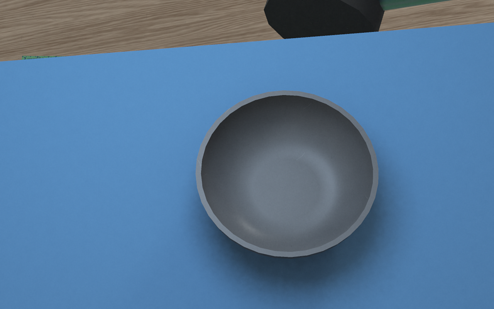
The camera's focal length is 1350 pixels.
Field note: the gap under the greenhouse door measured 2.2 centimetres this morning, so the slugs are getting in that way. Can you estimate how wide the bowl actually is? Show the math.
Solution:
Depth ~ 75.2 cm
Edge pixels: (225, 112), (349, 236)
Apparent size = sqrt((349 - 225)**2 + (236 - 112)**2) = 175 px
Physical size = depth * apparent size / focal length = 75.2 * 175 / 1350 = 9.7 cm
